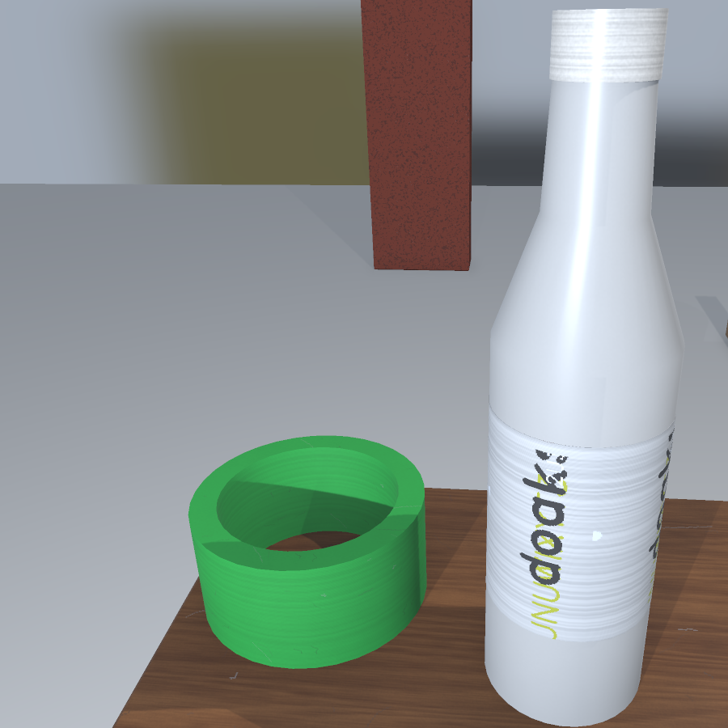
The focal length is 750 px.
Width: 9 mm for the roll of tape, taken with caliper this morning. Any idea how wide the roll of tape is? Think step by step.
9 mm can't be right, so I'll go by the picture.
Depth ~ 30.1 cm
Edge pixels: (198, 570), (424, 533)
Size in pixels = sqrt((424 - 198)**2 + (570 - 533)**2) = 229 px
Real size = depth * size in pixels / focal length = 30.1 * 229 / 750 = 9.2 cm
